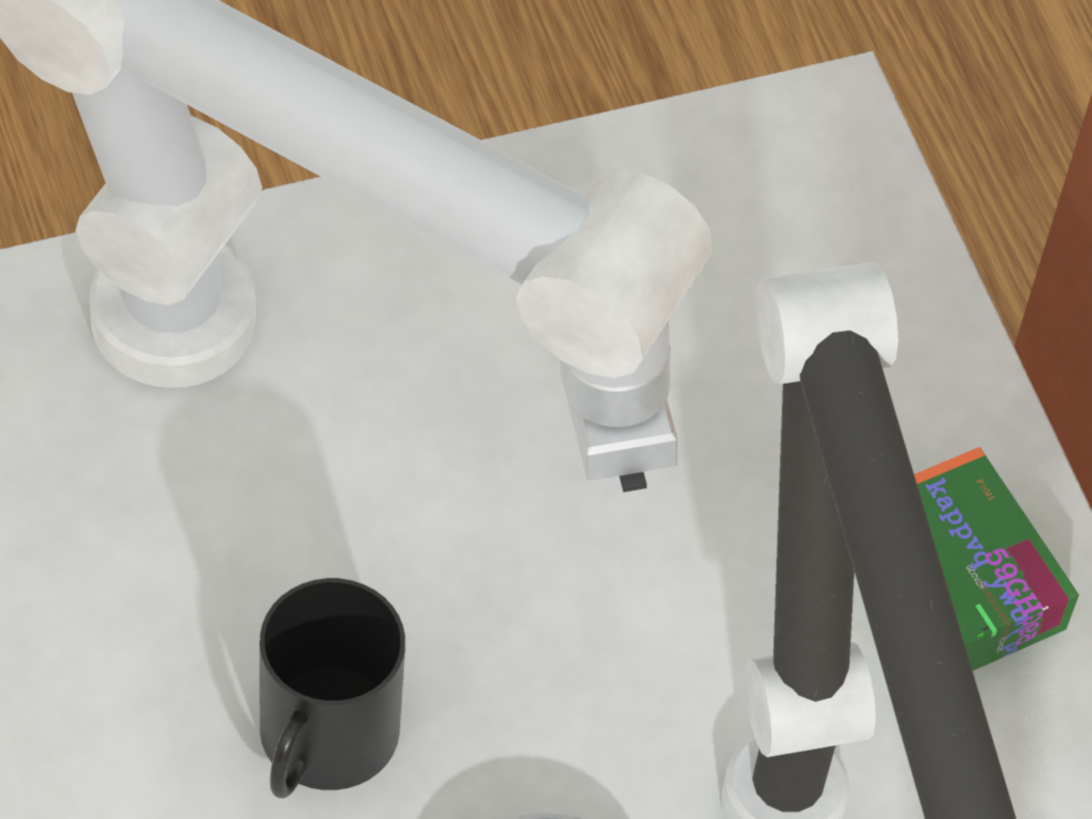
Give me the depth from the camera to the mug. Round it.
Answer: 2.4 meters
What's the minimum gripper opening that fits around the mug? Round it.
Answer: 0.1 meters
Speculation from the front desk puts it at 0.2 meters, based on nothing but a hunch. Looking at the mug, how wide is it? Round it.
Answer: 0.1 meters
